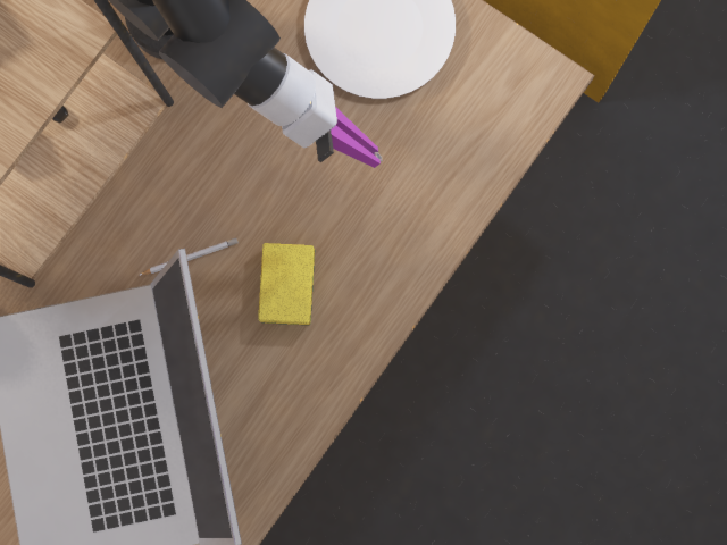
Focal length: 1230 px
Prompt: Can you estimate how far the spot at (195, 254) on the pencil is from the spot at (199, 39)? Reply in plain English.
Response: Straight line: 0.42 m.

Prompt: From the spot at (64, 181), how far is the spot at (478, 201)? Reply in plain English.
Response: About 0.57 m.

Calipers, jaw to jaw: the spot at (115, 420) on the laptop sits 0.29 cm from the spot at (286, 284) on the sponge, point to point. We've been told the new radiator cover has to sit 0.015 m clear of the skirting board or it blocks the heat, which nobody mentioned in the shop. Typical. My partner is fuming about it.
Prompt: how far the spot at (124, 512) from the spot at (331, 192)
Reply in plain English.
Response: ~0.51 m

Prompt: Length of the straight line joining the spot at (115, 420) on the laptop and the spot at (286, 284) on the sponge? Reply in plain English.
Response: I think there's been a mix-up: it looks like 0.29 m, not 0.29 cm.

